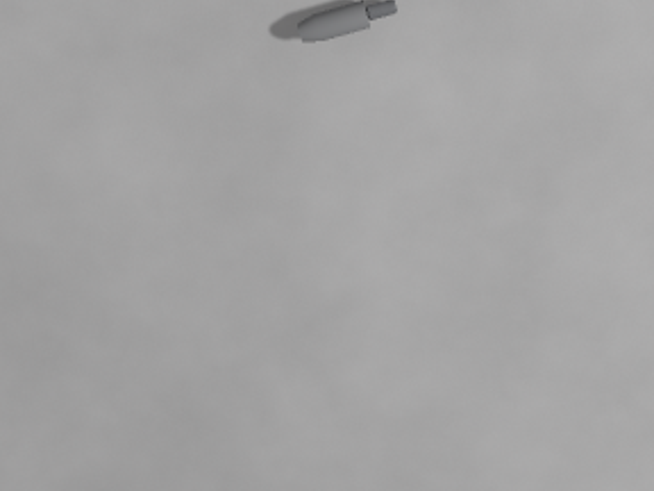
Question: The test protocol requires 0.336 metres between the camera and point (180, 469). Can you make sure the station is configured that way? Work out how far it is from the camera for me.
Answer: 0.454 metres.

